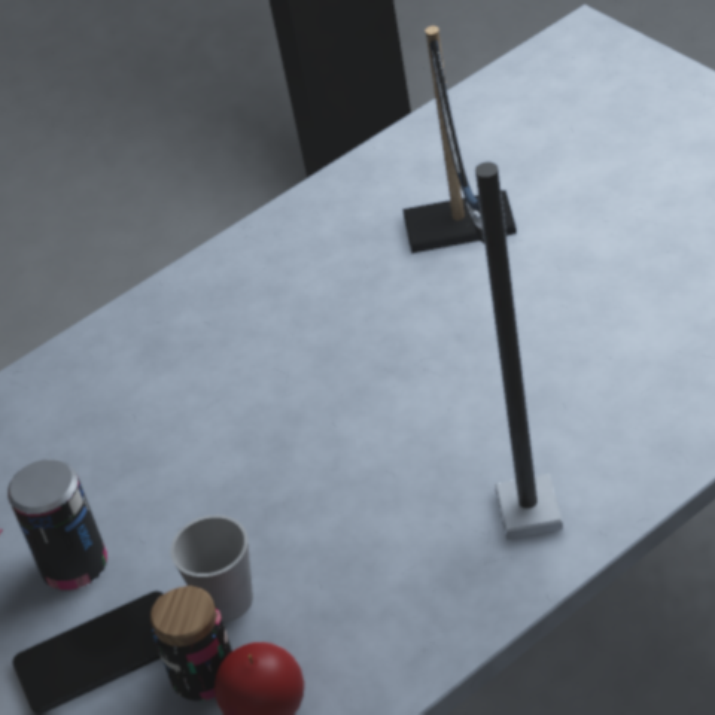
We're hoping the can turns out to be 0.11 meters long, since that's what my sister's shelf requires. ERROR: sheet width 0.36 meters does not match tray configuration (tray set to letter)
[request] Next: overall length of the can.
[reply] 0.13 meters
